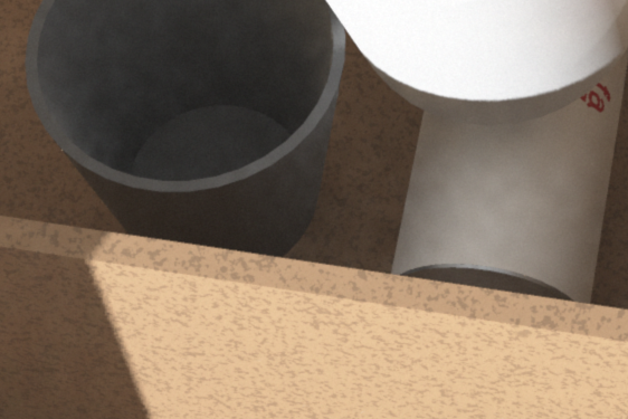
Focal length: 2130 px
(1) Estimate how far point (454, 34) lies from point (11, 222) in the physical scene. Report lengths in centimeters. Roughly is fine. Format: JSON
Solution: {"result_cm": 11}
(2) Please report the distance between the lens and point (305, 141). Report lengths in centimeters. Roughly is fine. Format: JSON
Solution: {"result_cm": 53}
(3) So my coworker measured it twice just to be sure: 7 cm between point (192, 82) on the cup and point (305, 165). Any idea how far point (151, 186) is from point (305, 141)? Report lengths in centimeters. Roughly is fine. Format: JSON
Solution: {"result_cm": 4}
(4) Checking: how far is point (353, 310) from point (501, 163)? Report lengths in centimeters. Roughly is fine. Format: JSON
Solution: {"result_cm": 9}
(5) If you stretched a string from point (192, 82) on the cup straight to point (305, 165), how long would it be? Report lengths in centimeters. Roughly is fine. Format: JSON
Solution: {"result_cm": 7}
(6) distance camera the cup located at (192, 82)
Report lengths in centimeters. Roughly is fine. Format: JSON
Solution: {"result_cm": 58}
